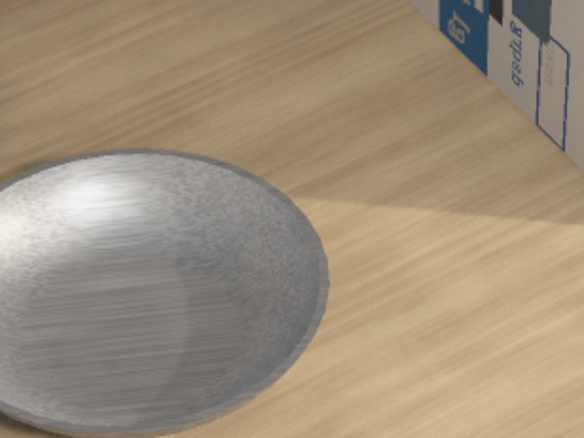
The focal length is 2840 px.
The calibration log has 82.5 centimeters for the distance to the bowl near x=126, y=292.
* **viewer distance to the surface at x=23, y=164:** 87.3 centimeters
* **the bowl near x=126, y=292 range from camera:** 82.5 centimeters
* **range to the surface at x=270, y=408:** 79.5 centimeters
